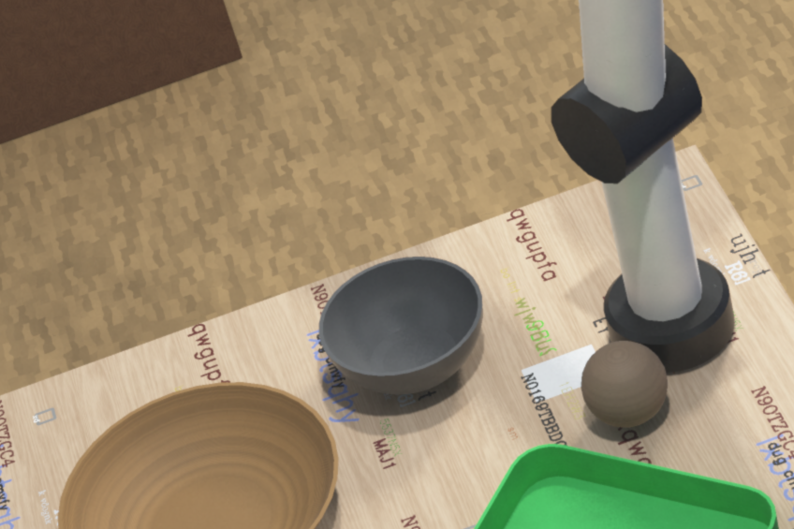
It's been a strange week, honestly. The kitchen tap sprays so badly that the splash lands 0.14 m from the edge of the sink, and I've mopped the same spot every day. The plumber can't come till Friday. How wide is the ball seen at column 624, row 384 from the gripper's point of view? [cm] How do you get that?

Distance ~ 164.0 cm
Opposite edges: (593, 353), (653, 414)
Span in the image = sqrt((653 - 593)**2 + (414 - 353)**2) = 86 px
Focal length ~ 2520 px
Physical span = distance * span in the image / focal length = 164.0 * 86 / 2520 = 5.6 cm
